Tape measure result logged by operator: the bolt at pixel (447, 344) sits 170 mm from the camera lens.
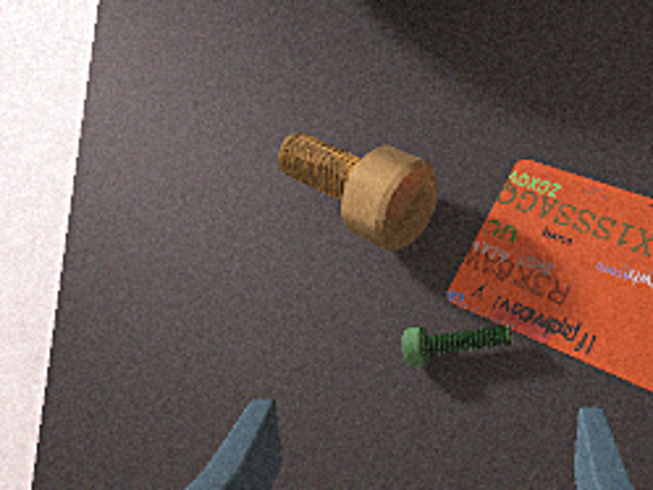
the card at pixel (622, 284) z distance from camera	160 mm.
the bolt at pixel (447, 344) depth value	170 mm.
